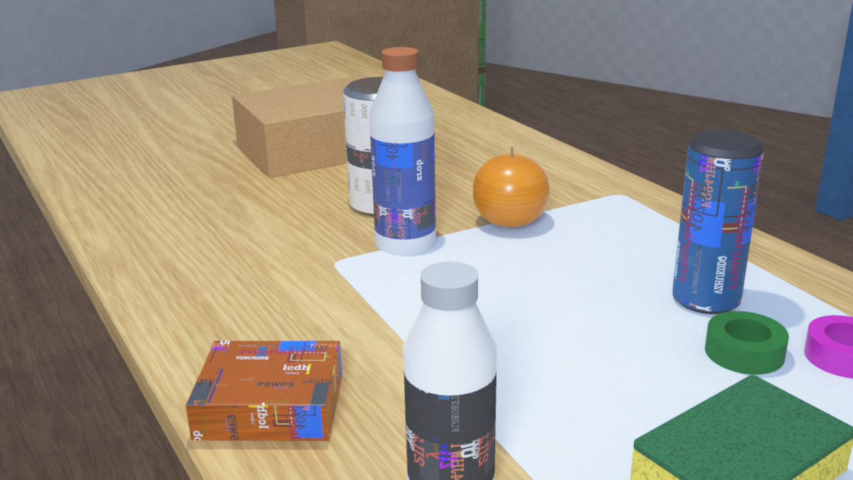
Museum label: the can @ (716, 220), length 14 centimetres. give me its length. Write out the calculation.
Physical span = 14.0 cm (given)
There's nothing to calculate: the length is 14.0 cm.
